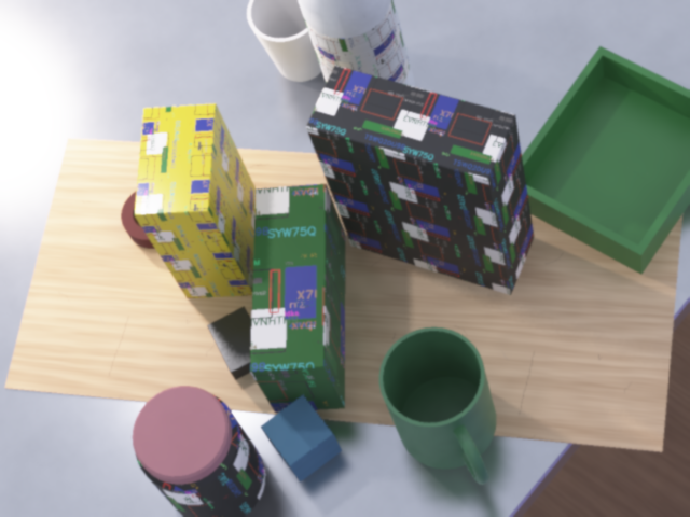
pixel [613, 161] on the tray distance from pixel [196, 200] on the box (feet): 1.2
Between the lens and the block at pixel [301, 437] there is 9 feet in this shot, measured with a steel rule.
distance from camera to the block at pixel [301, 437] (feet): 9
